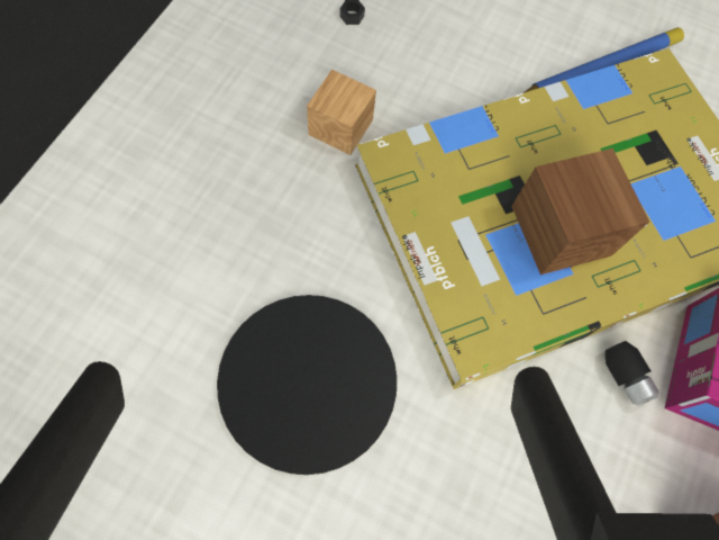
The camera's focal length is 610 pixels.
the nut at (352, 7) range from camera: 45.3 centimeters
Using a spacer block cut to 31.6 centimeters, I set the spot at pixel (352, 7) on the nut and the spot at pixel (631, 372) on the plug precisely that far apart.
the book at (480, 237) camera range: 36.6 centimeters
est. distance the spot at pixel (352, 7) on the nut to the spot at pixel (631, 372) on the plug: 31.6 centimeters
